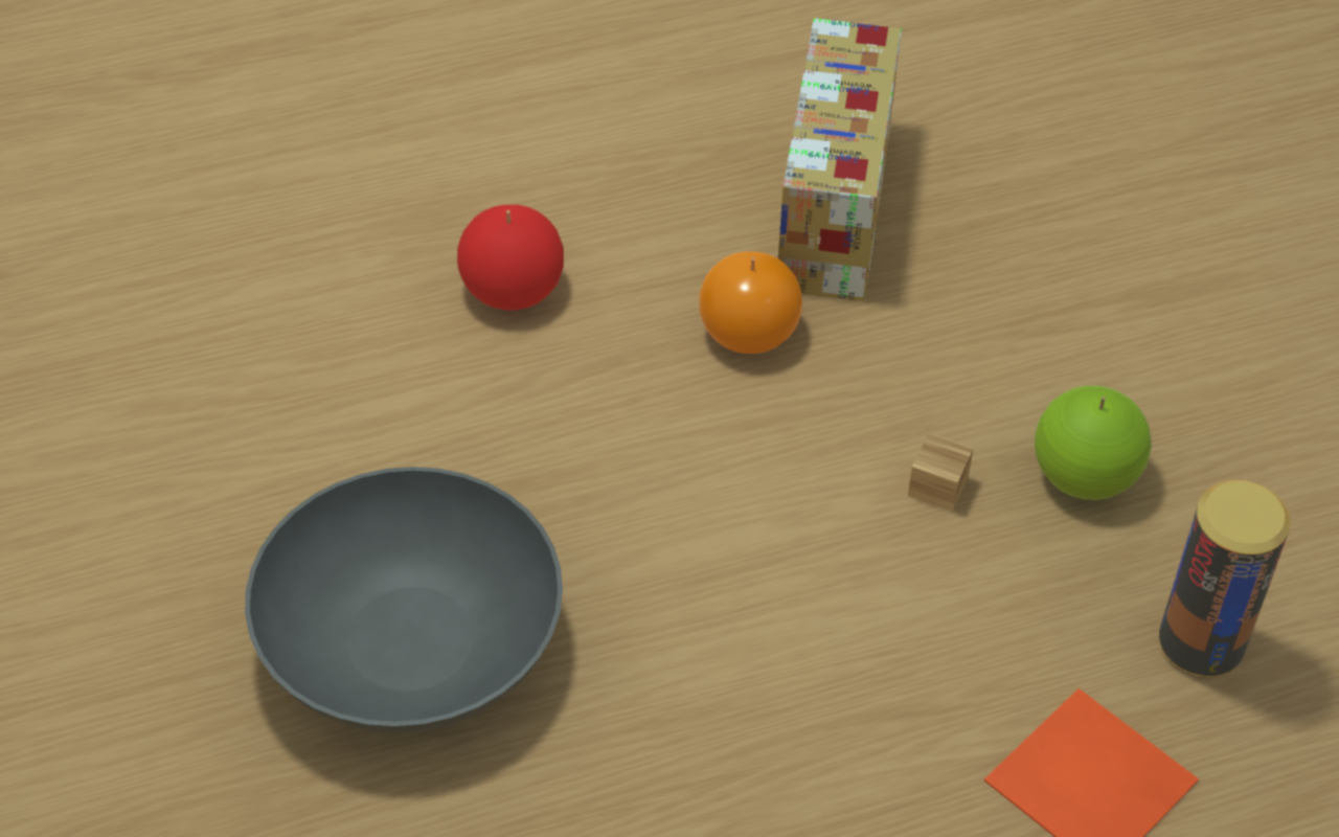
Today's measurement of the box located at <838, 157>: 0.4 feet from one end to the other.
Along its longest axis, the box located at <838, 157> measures 0.4 feet.
